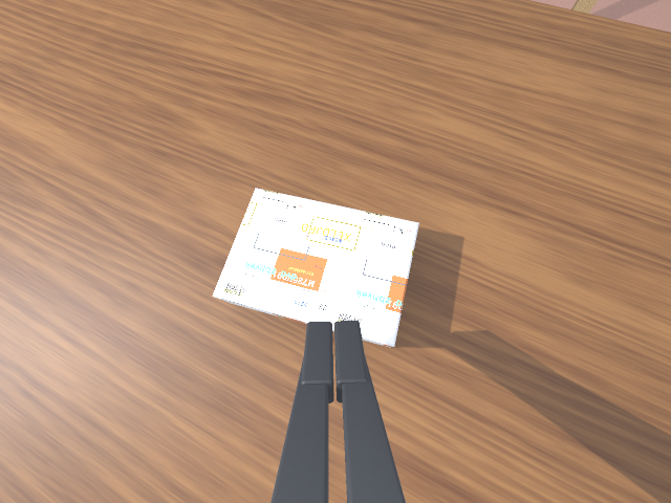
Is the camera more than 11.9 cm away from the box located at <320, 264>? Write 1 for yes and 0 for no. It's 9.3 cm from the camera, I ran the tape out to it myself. 0
